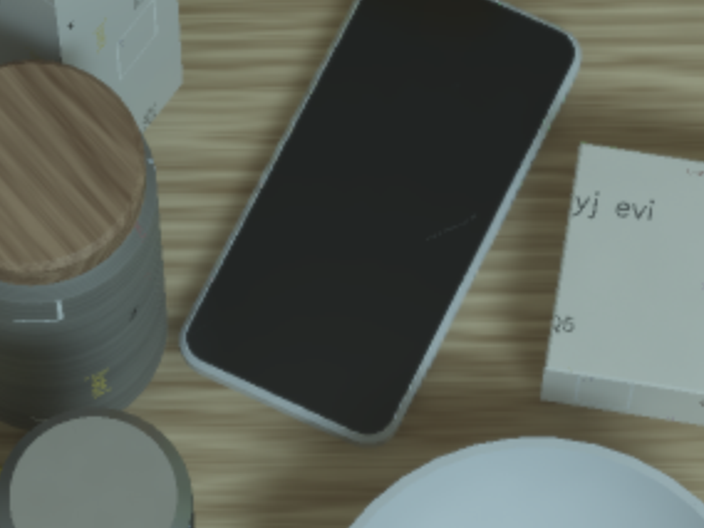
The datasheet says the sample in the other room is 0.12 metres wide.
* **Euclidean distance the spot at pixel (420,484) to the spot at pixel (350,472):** 0.05 metres.
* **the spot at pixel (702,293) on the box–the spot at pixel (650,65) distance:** 0.09 metres.
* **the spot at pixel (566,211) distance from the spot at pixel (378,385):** 0.08 metres.
